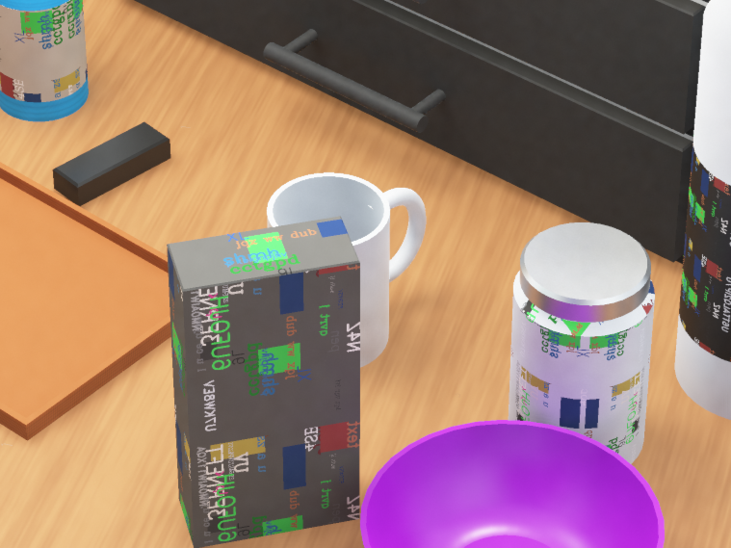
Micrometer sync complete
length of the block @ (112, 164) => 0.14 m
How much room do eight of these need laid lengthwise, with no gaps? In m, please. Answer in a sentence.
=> It works out to 1.12 m.
